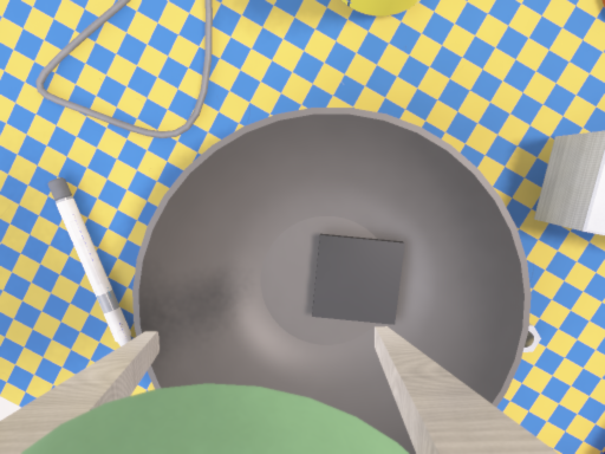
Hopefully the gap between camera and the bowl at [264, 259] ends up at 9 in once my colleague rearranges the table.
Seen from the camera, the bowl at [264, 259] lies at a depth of 10.9 in.
